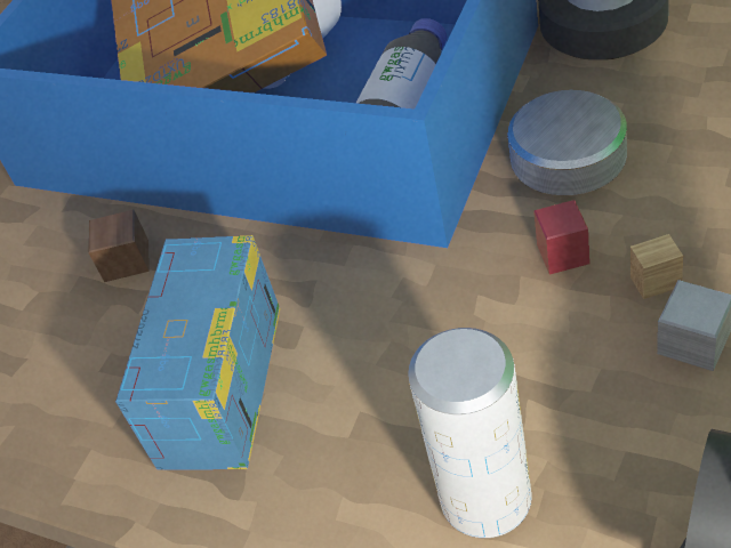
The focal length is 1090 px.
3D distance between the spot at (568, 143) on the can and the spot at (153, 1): 35.9 cm.
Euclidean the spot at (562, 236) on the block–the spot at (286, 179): 20.2 cm.
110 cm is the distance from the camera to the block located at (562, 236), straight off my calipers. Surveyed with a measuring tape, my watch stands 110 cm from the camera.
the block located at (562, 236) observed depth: 110 cm.
